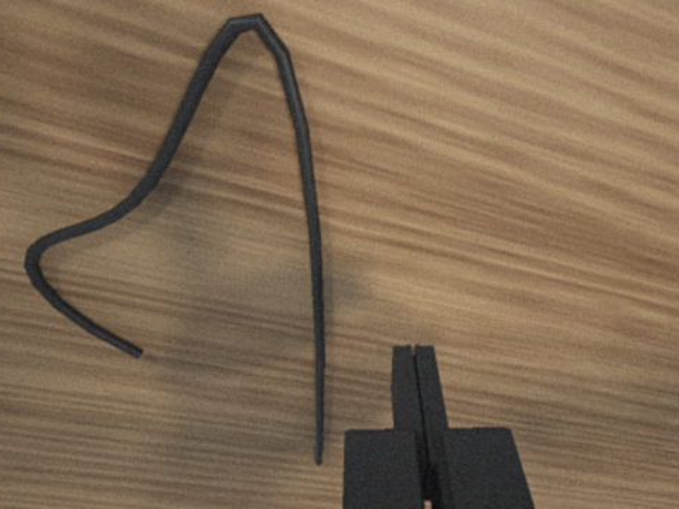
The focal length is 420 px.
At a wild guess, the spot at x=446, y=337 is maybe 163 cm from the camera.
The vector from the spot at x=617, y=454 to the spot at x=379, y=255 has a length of 19.9 cm.
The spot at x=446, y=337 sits 17.2 cm from the camera.
